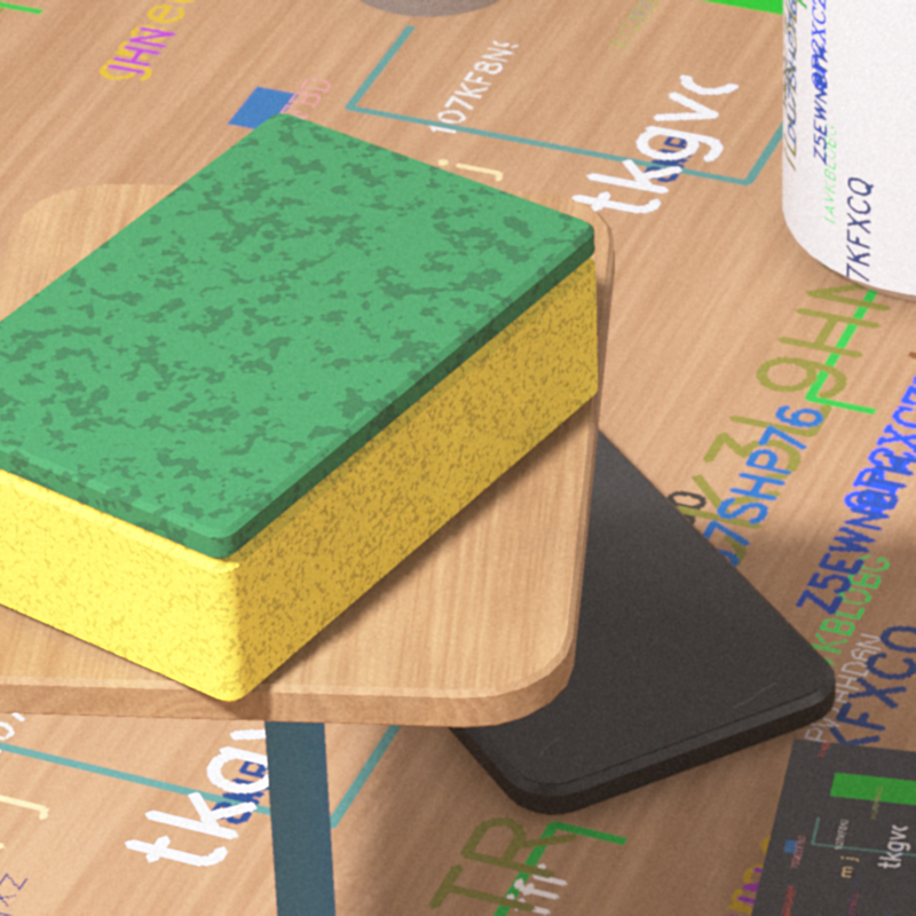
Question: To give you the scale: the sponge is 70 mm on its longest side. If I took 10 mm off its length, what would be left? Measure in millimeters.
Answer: 60 mm

